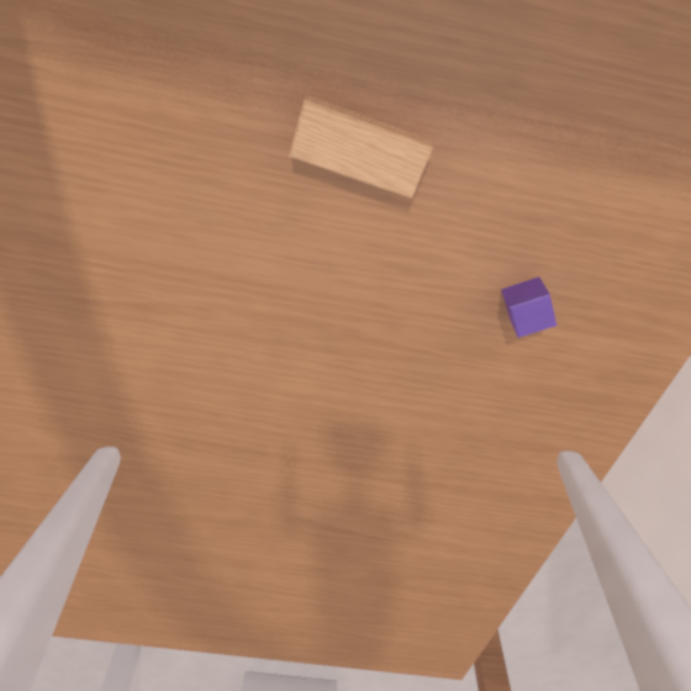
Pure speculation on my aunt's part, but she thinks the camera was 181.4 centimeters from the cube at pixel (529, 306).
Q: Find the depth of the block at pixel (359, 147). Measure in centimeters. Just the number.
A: 32.9
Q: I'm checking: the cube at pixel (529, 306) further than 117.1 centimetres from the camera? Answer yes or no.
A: no
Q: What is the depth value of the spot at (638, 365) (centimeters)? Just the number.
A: 44.7
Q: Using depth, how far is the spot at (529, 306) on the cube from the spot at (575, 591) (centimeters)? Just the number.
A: 201.6
